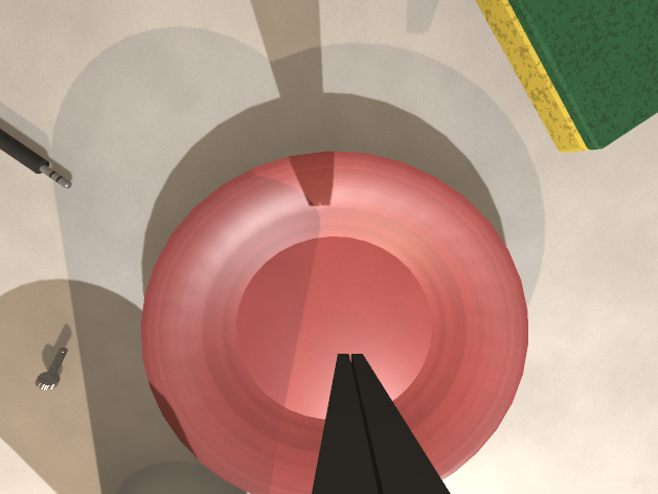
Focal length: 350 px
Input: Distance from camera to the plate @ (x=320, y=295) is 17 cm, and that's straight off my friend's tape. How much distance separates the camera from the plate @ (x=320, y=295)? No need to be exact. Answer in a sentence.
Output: Relative to the camera, the plate @ (x=320, y=295) sits at a depth of 17 cm.
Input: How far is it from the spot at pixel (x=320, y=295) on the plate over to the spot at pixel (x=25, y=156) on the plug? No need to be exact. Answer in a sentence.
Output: The direct distance between the spot at pixel (x=320, y=295) on the plate and the spot at pixel (x=25, y=156) on the plug works out to 15 cm.
